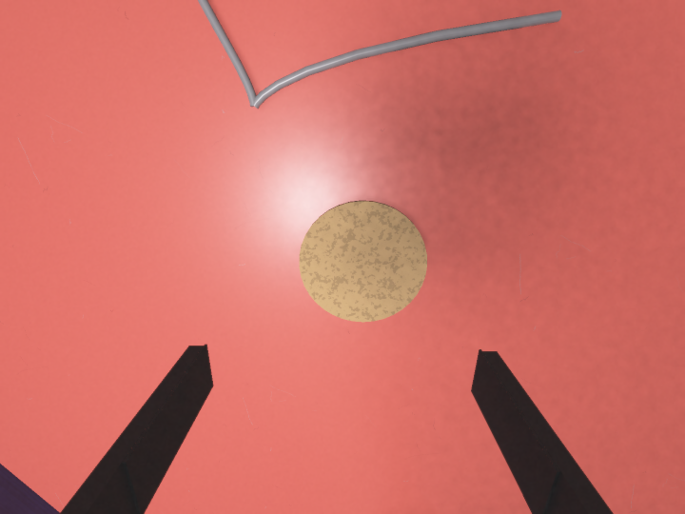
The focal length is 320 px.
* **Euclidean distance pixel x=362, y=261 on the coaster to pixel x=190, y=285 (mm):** 151
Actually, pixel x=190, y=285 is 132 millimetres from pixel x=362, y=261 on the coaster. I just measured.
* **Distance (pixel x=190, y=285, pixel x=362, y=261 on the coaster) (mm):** 132
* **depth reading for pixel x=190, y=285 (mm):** 241
